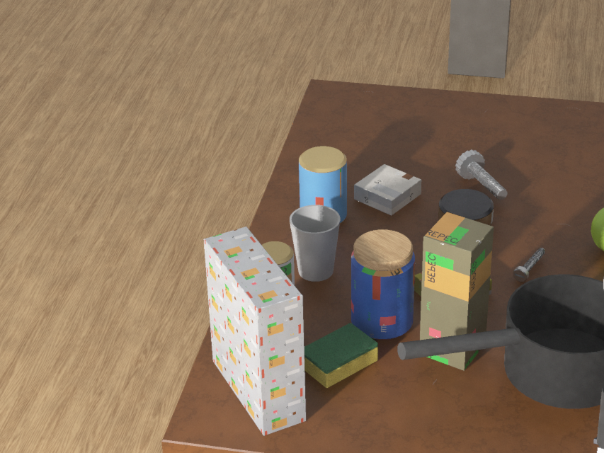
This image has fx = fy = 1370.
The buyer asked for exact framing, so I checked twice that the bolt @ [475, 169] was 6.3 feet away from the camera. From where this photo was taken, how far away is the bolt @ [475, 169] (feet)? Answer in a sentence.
In camera coordinates, the bolt @ [475, 169] has a depth of 6.3 feet.
